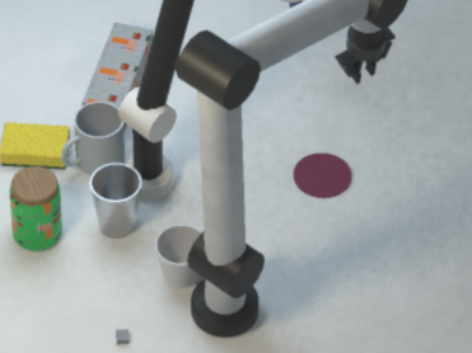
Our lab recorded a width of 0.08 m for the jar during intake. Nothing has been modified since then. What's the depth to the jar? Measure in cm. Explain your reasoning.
Actual span ≈ 8.0 cm (your figure)
Endpoints: (10, 210), (59, 207)
Apparent span = √((59 - 10)² + (210 - 207)²) = 49 px
Focal length ≈ 2520 px
Depth = focal length · actual span / apparent span = 2520 · 8.0 / 49 = 411.4 cm
